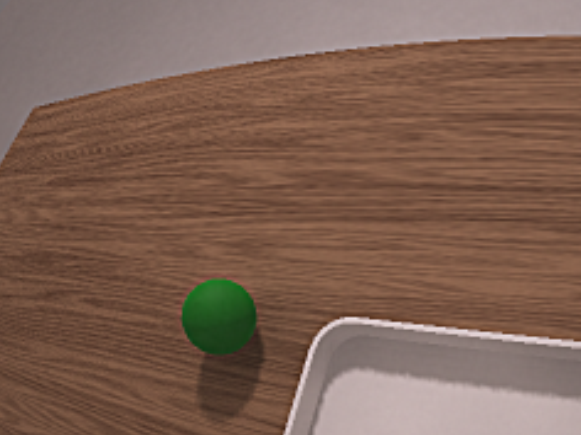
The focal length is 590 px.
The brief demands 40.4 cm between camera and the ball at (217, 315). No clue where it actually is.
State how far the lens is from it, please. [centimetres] 30.7
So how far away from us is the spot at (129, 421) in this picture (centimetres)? 34.8
